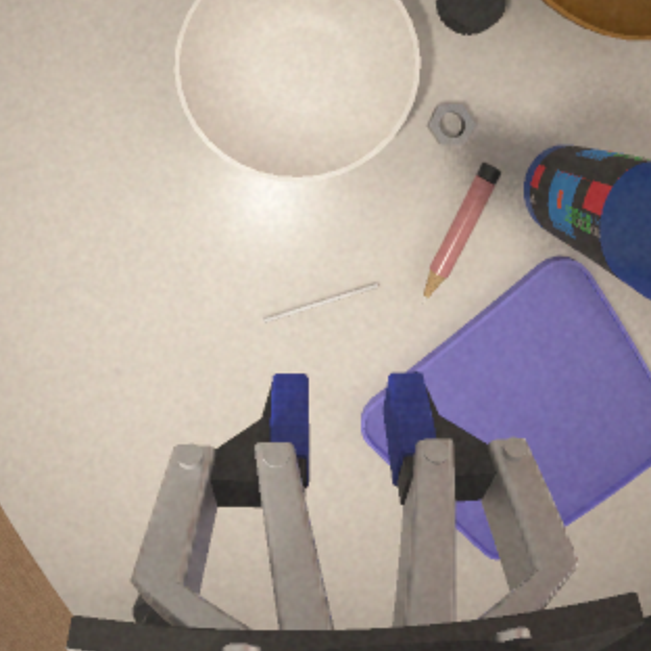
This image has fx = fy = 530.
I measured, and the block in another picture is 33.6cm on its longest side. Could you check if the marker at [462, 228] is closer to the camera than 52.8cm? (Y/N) Y
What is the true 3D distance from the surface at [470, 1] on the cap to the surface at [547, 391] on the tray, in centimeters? 28.2
